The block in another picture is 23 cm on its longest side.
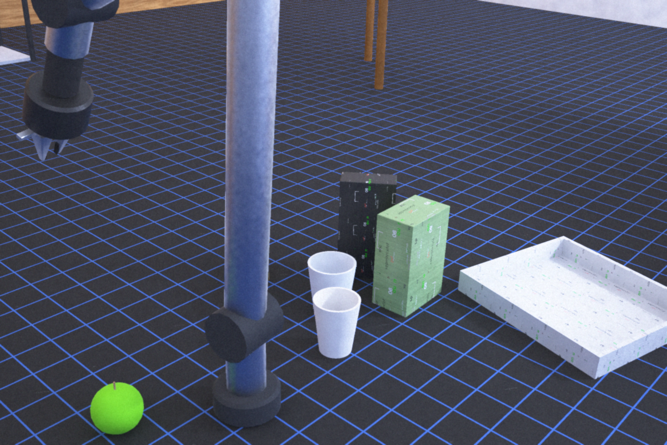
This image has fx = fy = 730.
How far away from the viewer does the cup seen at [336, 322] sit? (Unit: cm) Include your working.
Actual size ≈ 9.9 cm
Edge pixels: (337, 287), (337, 358)
Size in pixels = 358 − 287 = 71 px
Depth = focal length × actual size / size in pixels = 730 × 9.9 / 71 = 101.8 cm
